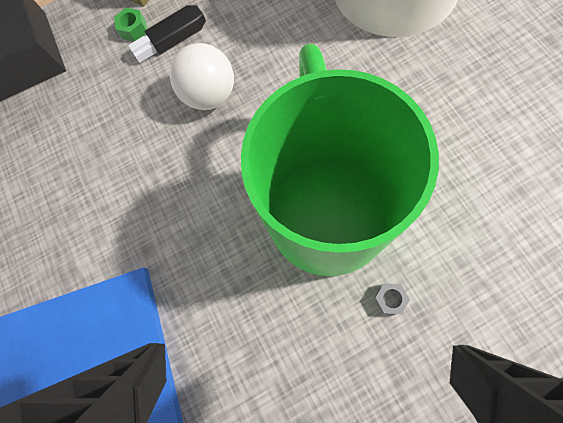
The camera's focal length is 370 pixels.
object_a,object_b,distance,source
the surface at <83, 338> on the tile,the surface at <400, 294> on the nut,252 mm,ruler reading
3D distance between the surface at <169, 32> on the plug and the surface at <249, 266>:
238 mm
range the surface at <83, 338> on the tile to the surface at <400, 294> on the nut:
252 mm
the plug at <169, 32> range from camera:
359 mm
